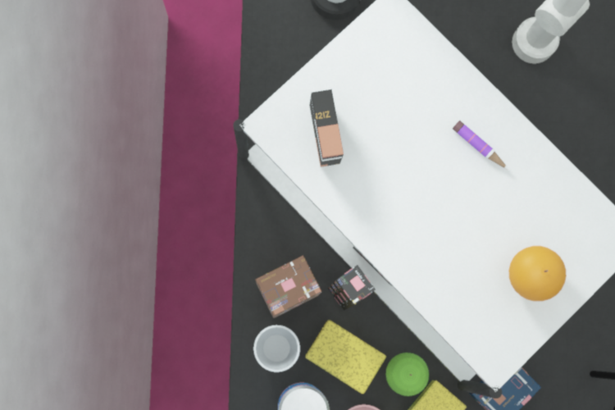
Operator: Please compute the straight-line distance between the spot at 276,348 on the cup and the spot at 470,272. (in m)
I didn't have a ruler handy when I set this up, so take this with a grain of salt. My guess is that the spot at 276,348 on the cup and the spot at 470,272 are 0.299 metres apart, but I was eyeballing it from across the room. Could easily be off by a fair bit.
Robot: approximately 0.35 m
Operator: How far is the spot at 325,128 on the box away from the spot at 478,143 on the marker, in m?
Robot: approximately 0.22 m
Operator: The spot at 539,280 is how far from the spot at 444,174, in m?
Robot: approximately 0.197 m
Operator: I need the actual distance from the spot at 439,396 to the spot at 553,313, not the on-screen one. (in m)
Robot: approximately 0.247 m
